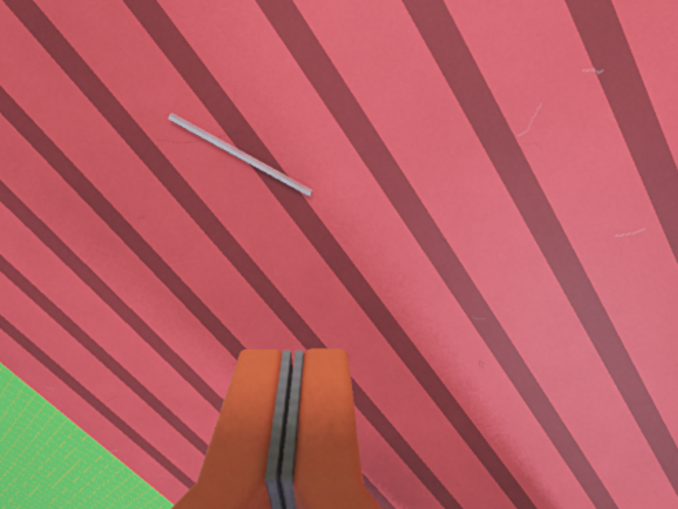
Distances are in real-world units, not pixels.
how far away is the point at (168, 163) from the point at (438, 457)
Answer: 21.2 cm
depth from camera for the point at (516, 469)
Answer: 24.2 cm
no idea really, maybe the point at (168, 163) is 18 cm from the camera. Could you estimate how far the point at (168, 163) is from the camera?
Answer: 18.4 cm
